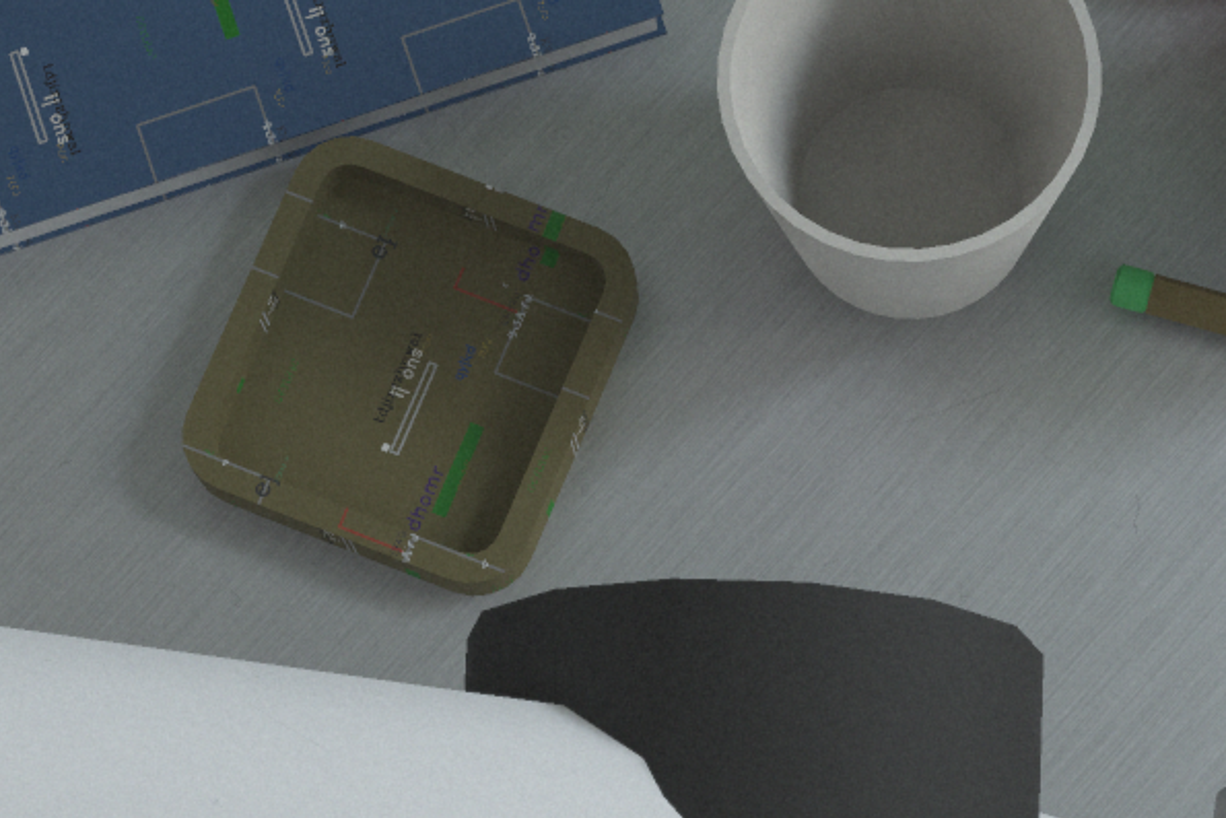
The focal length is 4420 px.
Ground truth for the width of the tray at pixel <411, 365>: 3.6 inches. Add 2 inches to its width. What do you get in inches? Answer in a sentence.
That comes to 5.6 inches.

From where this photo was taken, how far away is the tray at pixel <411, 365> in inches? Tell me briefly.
Depth: 43.1 inches.

